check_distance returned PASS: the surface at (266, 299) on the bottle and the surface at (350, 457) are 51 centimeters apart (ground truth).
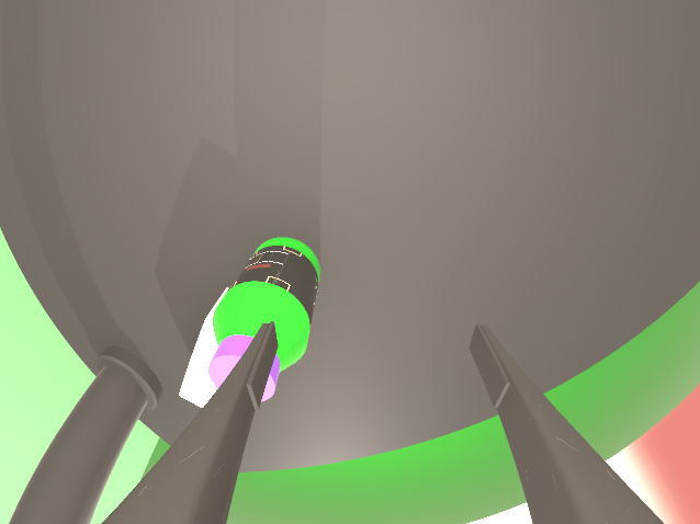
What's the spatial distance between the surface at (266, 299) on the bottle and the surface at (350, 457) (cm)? 51
